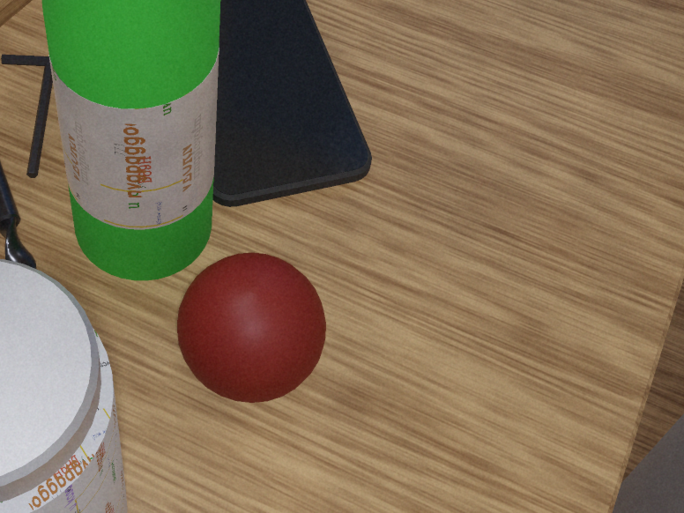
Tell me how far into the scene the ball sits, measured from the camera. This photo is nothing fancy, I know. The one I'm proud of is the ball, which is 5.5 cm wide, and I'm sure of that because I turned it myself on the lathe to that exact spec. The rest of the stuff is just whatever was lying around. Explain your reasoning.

Physical size ≈ 5.5 cm (as stated)
Edges: (177, 327), (325, 327)
Size in pixels = 325 − 177 = 148 px
Focal length ≈ 1130 px
Distance from the camera = focal length × physical size ÷ size in pixels = 1130 × 5.5 ÷ 148 = 42.0 cm
